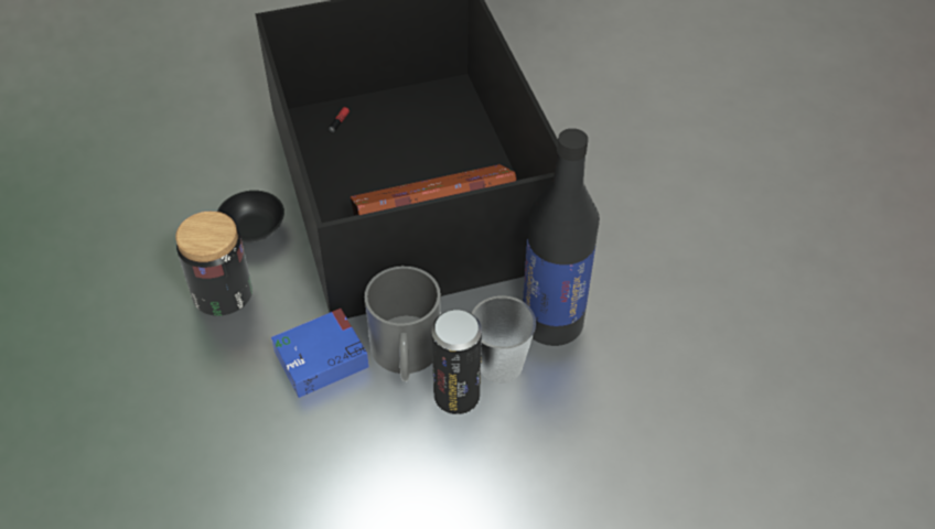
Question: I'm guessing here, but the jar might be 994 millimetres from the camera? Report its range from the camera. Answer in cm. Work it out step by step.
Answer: Actual size ≈ 12.8 cm
Edges: (200, 212), (226, 314)
Apparent size = √((226 − 200)² + (314 − 212)²) = 105 px
Focal length ≈ 1040 px
Distance from the camera = focal length × actual size / apparent size = 1040 × 12.8 / 105 = 126.8 cm
